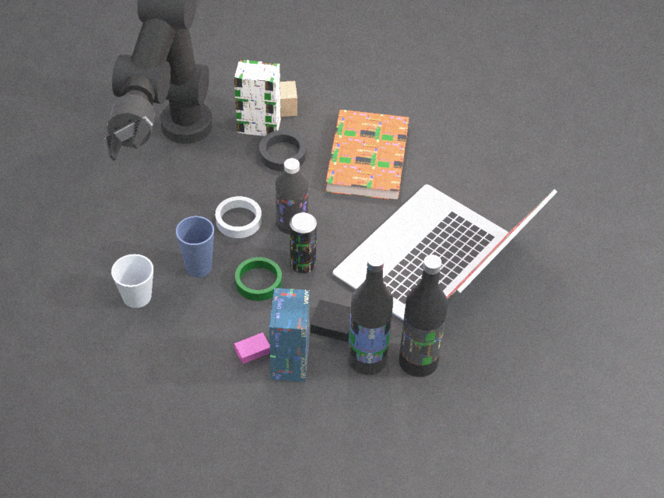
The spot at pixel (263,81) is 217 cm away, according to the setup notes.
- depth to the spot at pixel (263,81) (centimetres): 217
